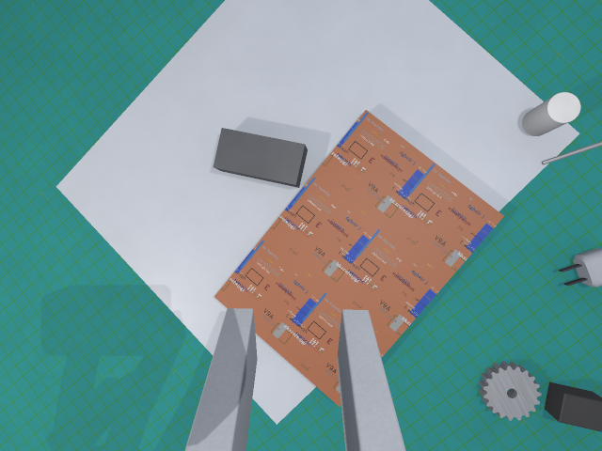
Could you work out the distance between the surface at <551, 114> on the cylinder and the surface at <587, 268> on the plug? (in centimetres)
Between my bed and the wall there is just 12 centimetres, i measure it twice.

approximately 13.4 centimeters

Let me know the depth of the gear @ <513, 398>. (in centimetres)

approximately 32.8 centimeters

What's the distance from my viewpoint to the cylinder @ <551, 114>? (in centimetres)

approximately 29.7 centimeters

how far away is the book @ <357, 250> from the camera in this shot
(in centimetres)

approximately 34.3 centimeters

